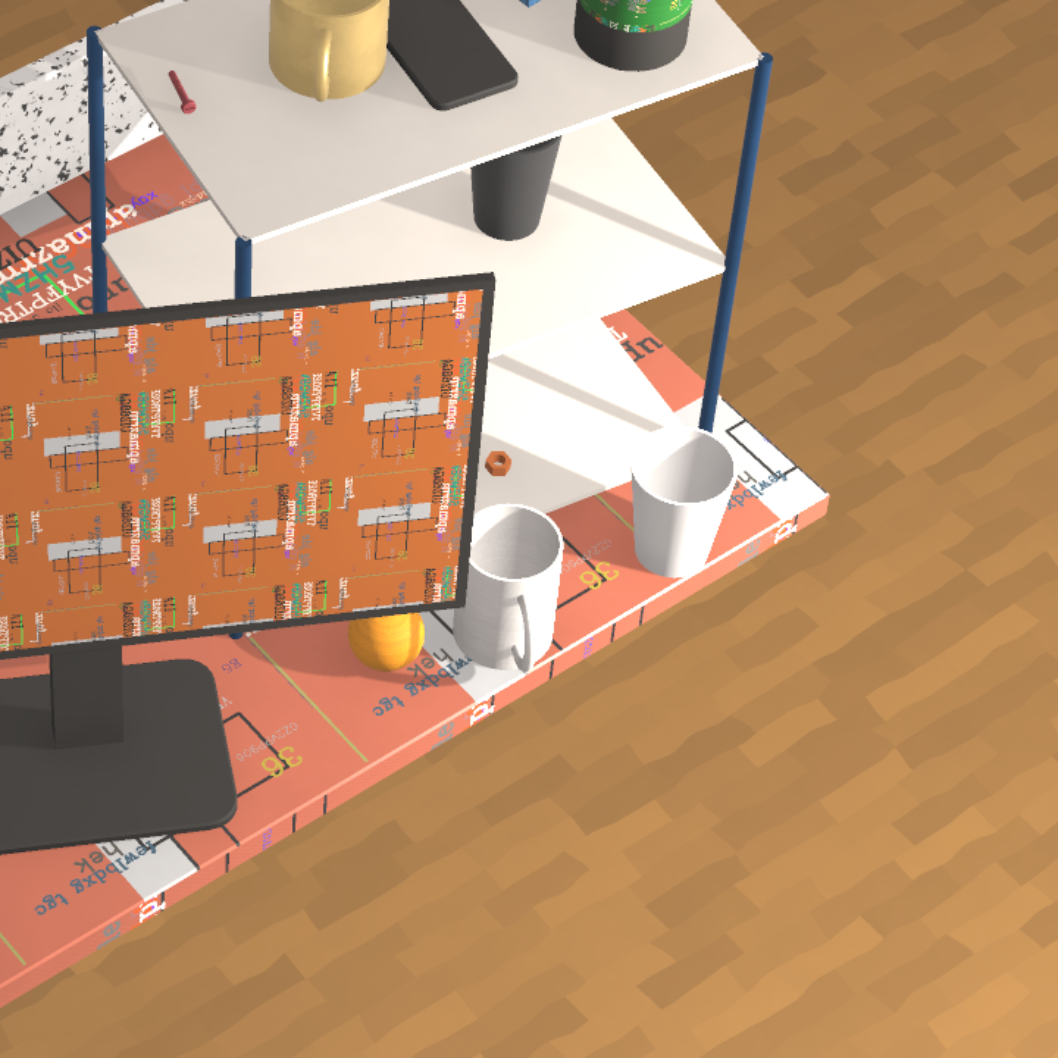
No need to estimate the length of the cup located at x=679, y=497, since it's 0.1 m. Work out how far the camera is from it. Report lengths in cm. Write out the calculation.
Physical size = 10.0 cm (from the question)
Opposite edges: (684, 426), (684, 576)
Apparent size = 576 - 426 = 150 px
Focal length: about 3780 px
Distance = focal length * physical size / apparent size = 3780 * 10.0 / 150 = 252.0 cm
